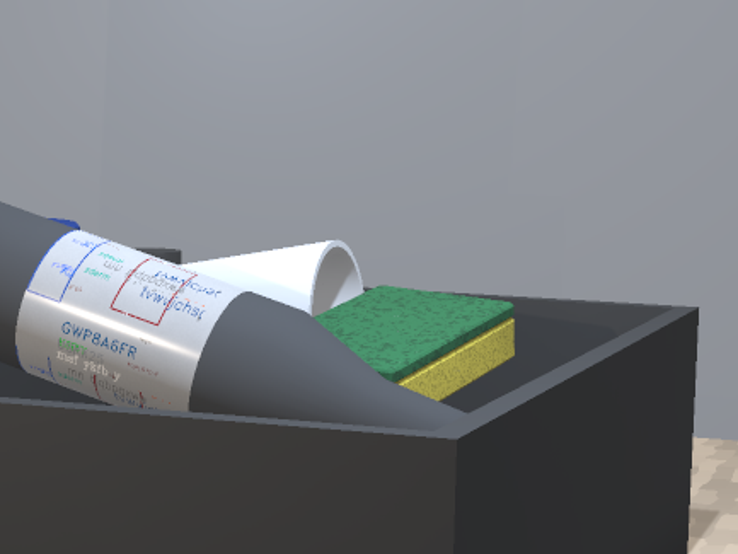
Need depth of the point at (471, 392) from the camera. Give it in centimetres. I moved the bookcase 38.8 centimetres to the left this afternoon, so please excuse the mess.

99.5 centimetres

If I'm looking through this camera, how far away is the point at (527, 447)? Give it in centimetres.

66.8 centimetres

